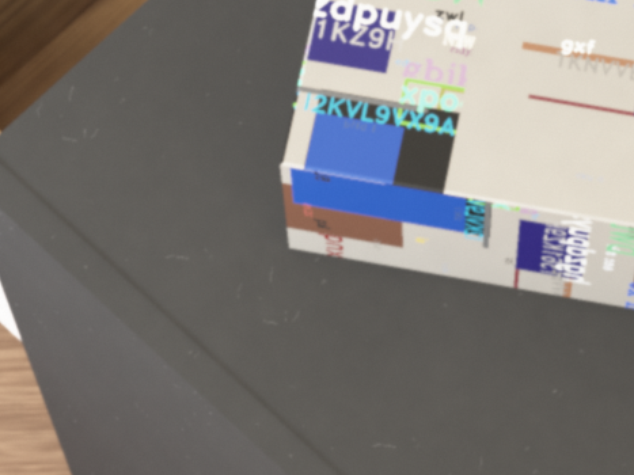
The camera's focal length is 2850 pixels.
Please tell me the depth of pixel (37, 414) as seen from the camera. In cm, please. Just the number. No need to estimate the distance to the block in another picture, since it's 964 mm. 128.4
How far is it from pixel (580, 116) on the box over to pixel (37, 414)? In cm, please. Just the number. 51.6
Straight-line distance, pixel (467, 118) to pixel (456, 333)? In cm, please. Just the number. 7.7
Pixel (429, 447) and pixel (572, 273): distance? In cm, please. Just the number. 6.7
